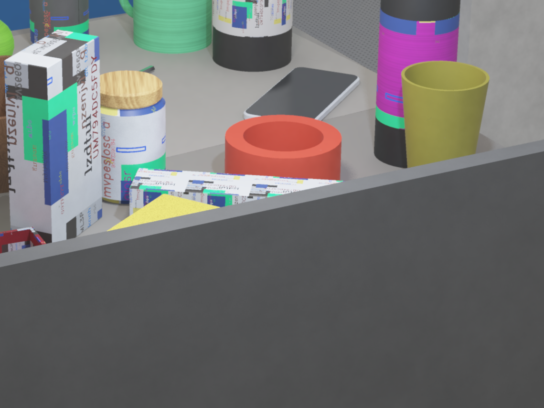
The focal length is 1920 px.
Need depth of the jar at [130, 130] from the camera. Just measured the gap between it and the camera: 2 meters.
2 meters
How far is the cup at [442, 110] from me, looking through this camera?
2.02 meters
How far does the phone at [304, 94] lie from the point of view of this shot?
2.33 meters
